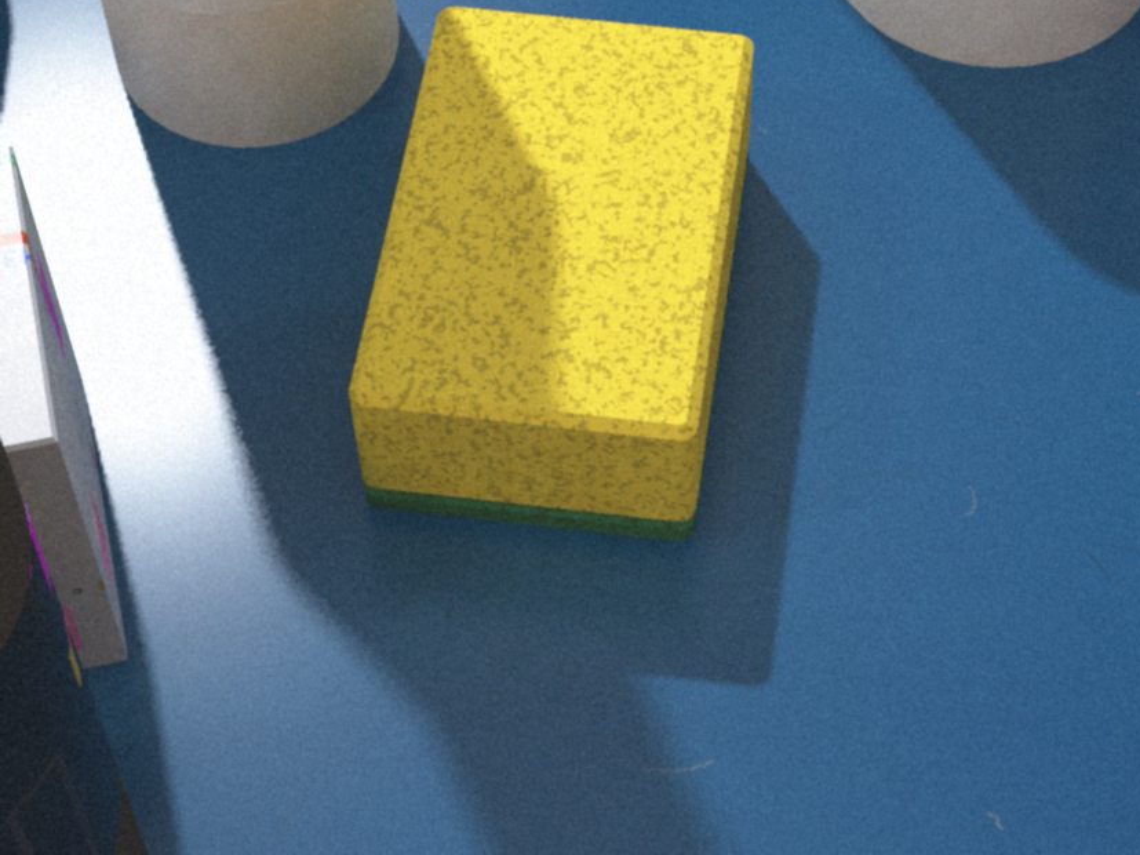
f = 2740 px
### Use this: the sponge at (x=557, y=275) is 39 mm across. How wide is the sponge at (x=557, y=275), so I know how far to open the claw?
39 mm.

